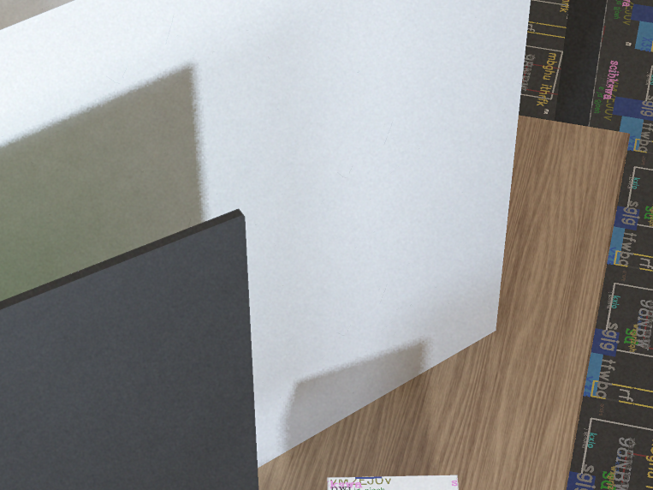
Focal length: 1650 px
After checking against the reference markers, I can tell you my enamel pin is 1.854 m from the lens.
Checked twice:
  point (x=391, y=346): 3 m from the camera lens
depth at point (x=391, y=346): 3 m
